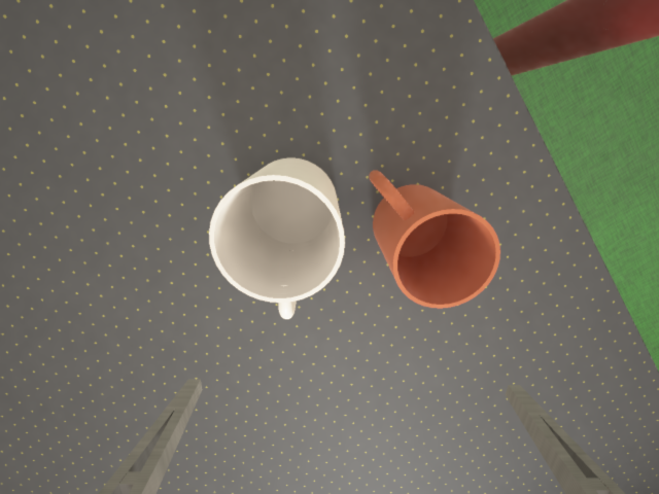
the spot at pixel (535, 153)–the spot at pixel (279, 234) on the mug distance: 25cm
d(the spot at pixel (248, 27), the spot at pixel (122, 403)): 43cm
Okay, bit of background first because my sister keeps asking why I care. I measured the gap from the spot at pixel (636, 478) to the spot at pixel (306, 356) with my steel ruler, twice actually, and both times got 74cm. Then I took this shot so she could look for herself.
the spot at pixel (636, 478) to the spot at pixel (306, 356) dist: 74cm
